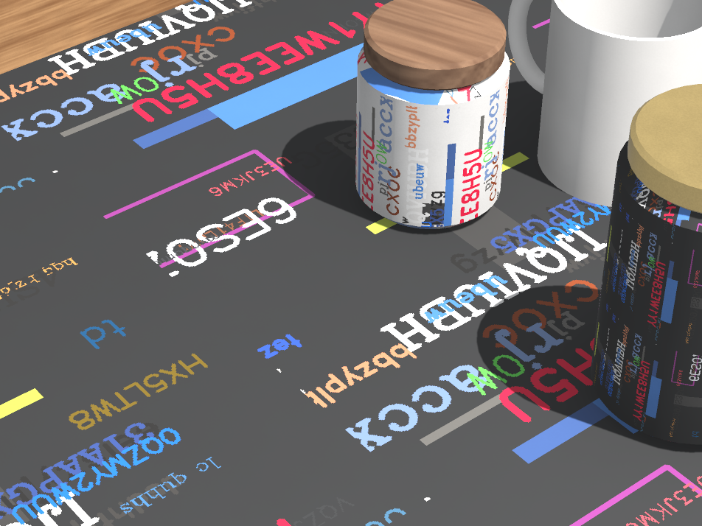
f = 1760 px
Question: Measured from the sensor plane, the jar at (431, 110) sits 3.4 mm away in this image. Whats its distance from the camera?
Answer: It looks closer to 848 mm, so I'd double-check that 3.4 mm.

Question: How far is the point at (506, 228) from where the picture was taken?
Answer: Around 901 mm.

